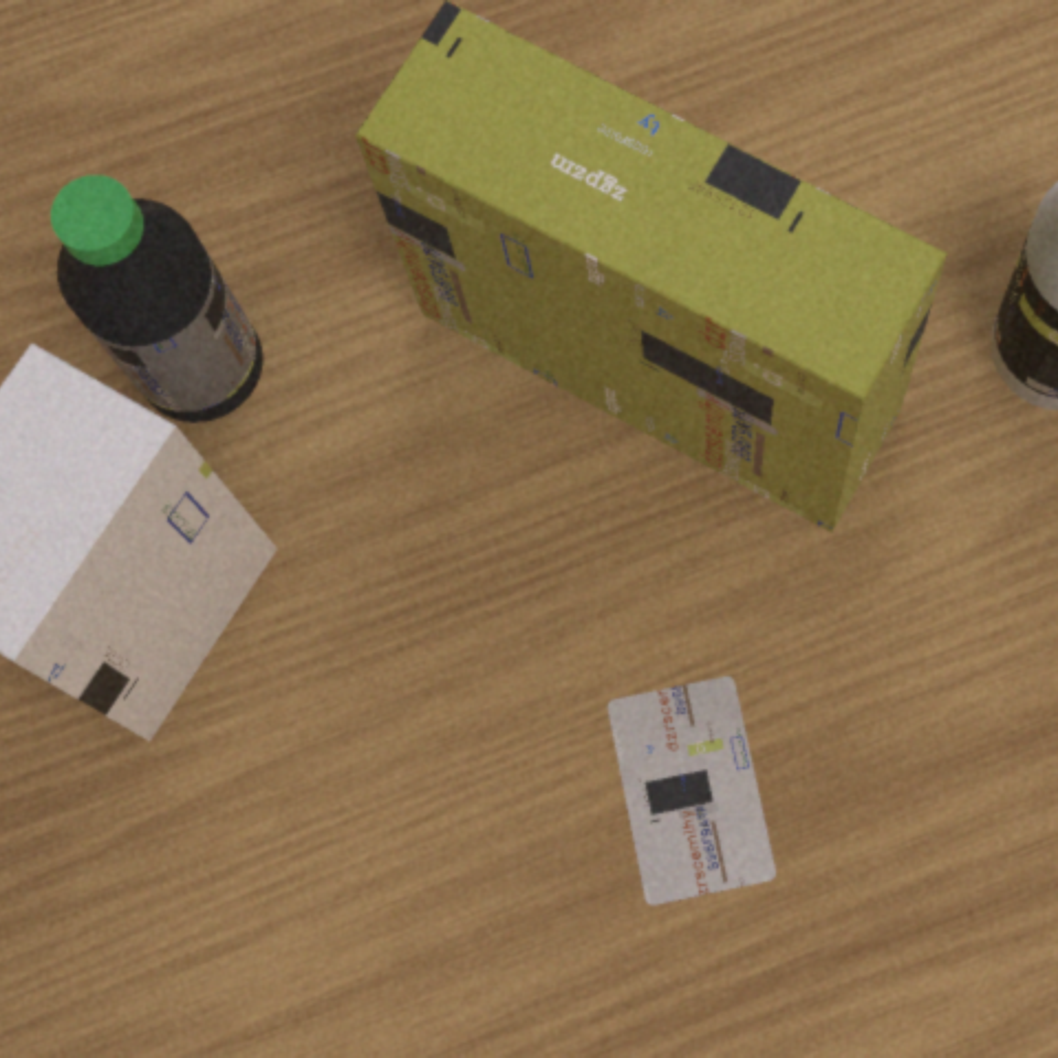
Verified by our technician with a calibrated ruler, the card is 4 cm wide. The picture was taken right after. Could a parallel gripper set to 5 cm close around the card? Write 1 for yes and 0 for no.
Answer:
1
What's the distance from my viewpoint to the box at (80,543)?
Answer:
about 48 cm
